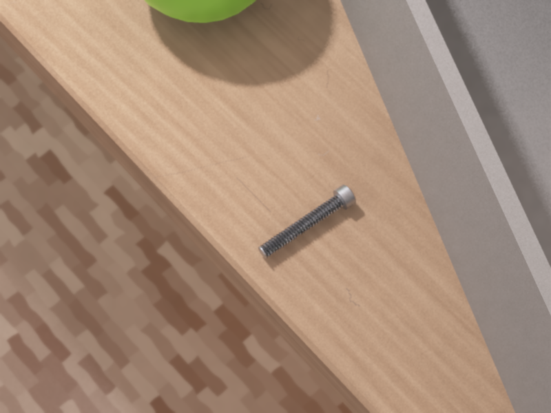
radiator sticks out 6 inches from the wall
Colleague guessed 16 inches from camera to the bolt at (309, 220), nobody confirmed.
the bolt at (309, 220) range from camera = 15 inches
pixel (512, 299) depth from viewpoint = 12 inches
